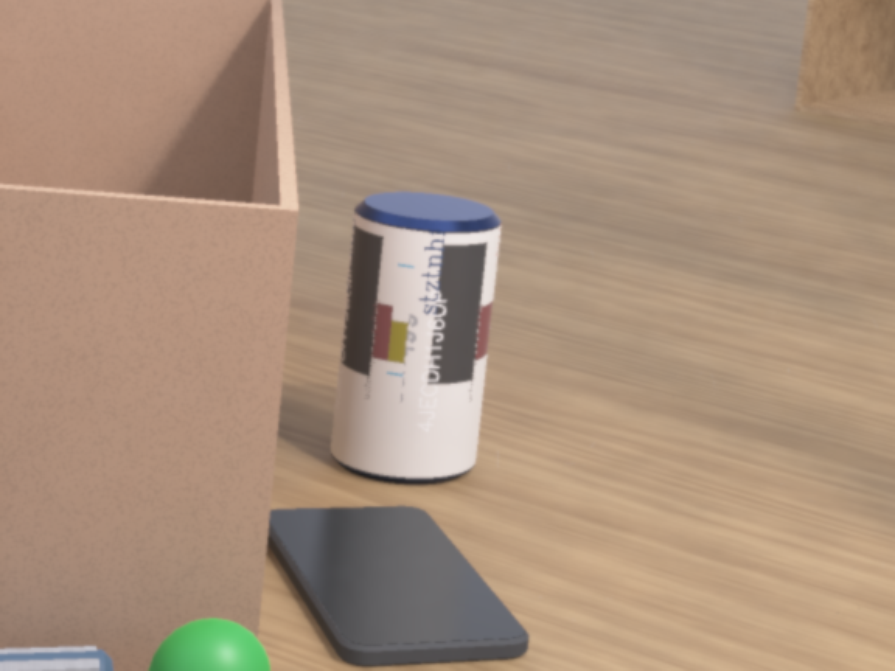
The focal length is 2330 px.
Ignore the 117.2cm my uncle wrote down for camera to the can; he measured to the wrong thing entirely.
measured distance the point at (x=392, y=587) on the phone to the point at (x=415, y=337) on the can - 15.7cm
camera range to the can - 103cm
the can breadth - 6.4cm
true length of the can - 13.1cm
